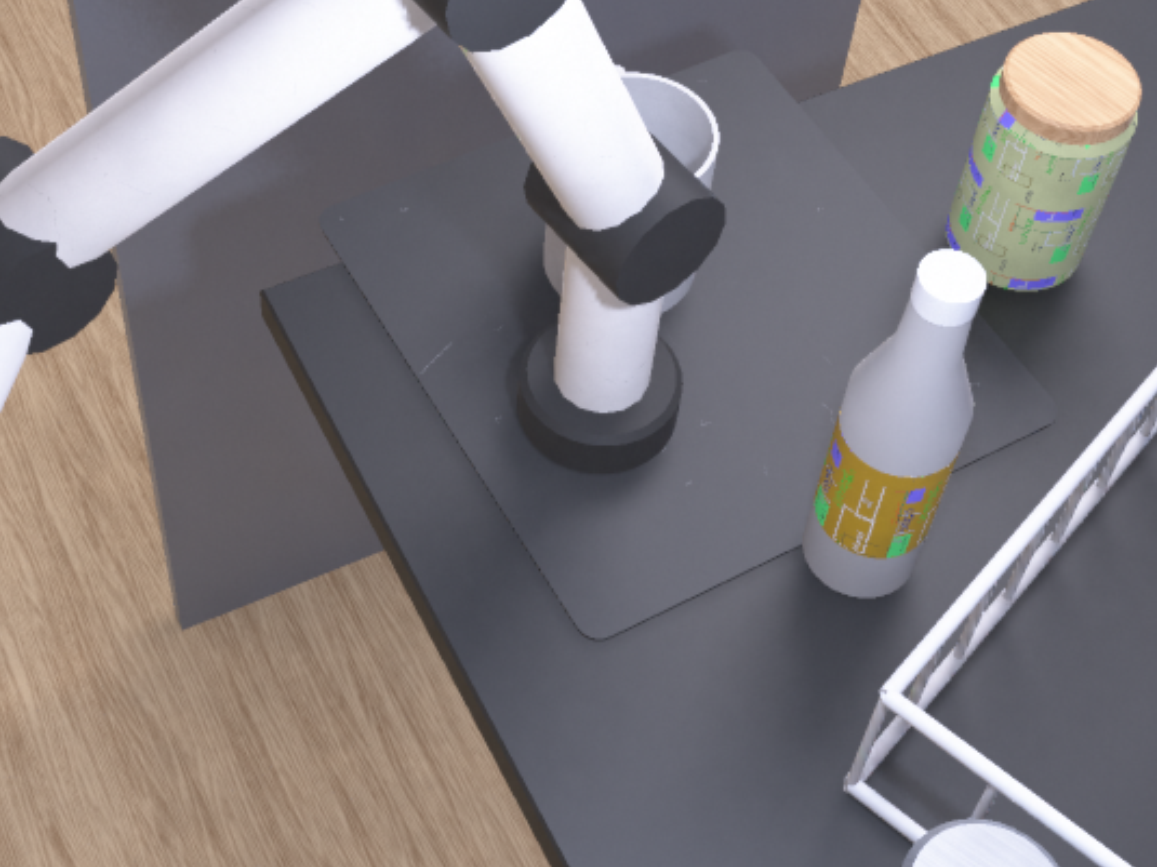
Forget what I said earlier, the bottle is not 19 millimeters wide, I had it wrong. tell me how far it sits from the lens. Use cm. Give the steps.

Physical size ≈ 5.8 cm
Edges: (841, 403), (960, 442)
Size in the image = √((960 − 841)² + (442 − 403)²) = 125 px
Focal length ≈ 2040 px
Depth = focal length × physical size / size in the image = 2040 × 5.8 / 125 = 94.7 cm
